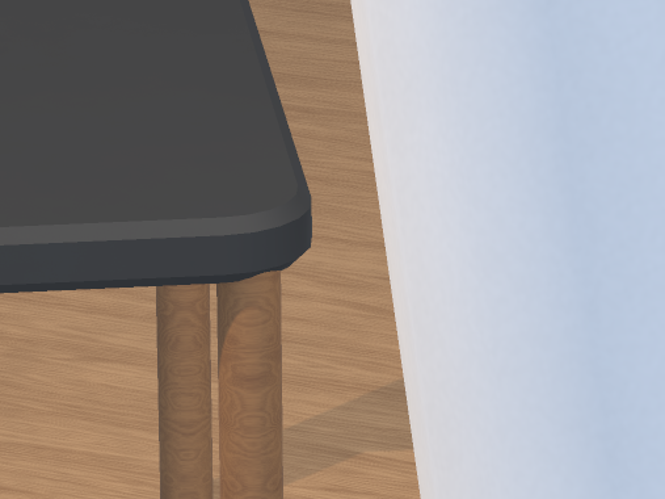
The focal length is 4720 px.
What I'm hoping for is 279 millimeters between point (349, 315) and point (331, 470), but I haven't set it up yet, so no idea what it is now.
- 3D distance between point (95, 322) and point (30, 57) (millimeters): 957
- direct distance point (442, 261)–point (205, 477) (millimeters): 2117
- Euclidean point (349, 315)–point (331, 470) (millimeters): 266
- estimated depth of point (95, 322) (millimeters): 3172
